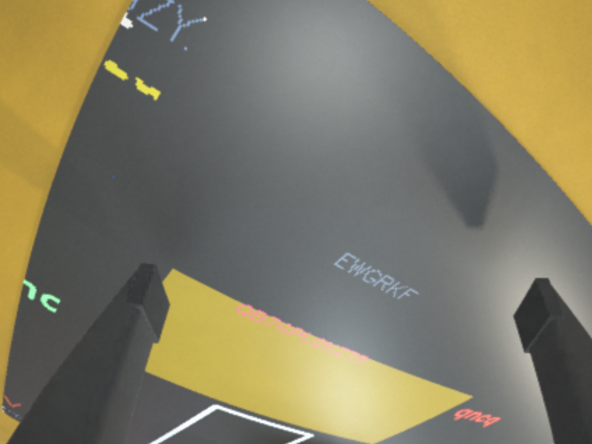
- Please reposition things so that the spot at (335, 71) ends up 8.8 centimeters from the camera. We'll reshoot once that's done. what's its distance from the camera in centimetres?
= 9
